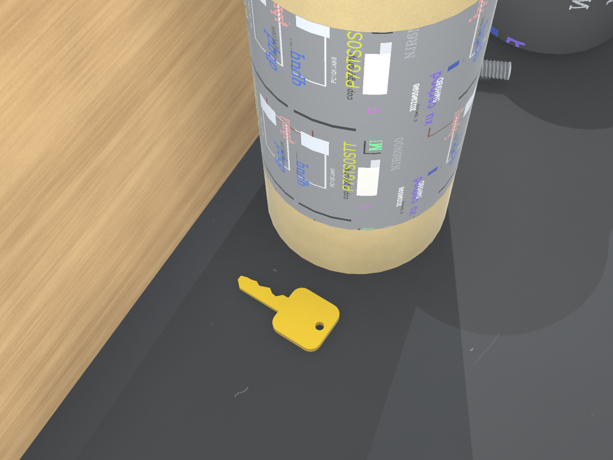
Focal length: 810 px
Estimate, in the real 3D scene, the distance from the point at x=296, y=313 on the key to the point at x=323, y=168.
around 82 mm
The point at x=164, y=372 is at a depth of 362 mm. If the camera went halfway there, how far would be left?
181 mm
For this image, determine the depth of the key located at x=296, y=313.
around 372 mm
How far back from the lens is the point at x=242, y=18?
around 353 mm
